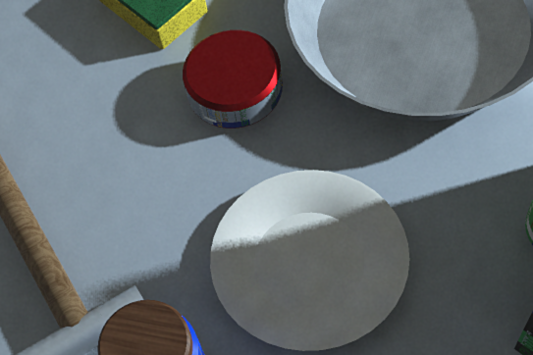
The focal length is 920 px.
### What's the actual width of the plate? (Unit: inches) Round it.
about 6 in

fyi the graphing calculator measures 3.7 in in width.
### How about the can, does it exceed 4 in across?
nope

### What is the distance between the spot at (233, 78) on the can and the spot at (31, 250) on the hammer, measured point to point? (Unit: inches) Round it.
about 9 in

